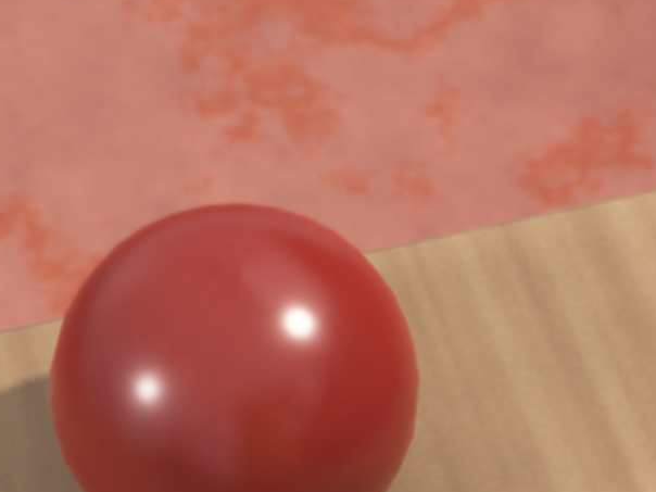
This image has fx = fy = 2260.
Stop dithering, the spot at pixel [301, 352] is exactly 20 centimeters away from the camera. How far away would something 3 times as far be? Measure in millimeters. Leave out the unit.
600
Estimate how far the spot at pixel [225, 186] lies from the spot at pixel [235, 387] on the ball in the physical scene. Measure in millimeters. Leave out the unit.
893
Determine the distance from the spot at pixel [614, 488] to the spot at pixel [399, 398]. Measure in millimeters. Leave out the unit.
34
